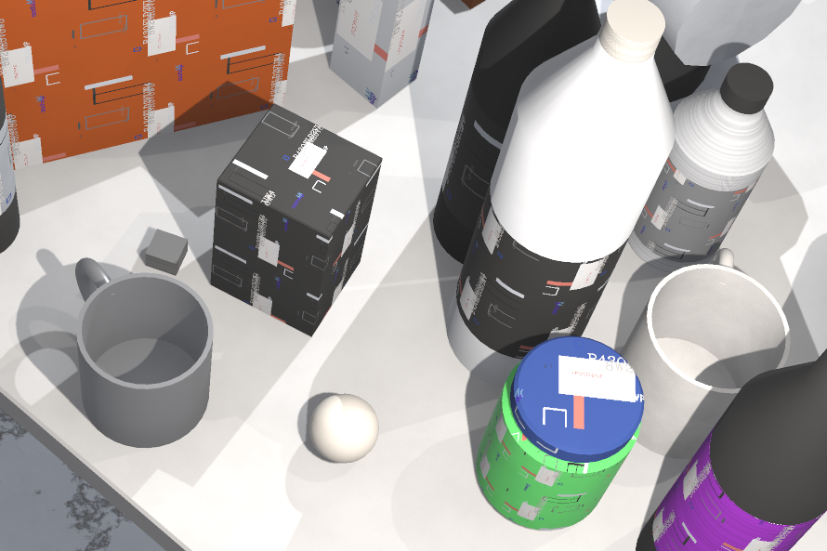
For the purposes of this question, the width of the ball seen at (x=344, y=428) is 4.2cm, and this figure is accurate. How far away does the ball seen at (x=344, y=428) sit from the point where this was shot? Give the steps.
Physical size ≈ 4.2 cm (from the question)
Endpoints: (309, 428), (378, 428)
Size in the image = 378 − 309 = 69 px
Focal length ≈ 1550 px
Depth = focal length × physical size ÷ size in the image = 1550 × 4.2 ÷ 69 = 94.3 cm
